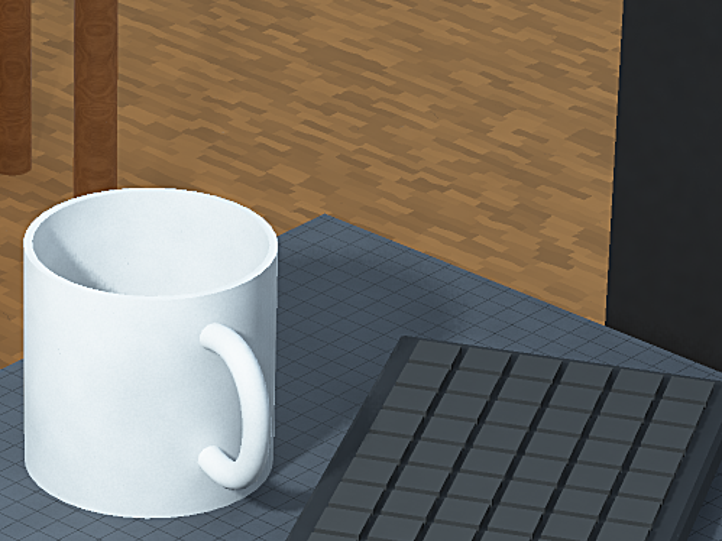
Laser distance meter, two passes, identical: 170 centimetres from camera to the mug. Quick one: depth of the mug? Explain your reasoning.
Distance from the camera = 170.0 cm (given)
Answer: 170.0 cm
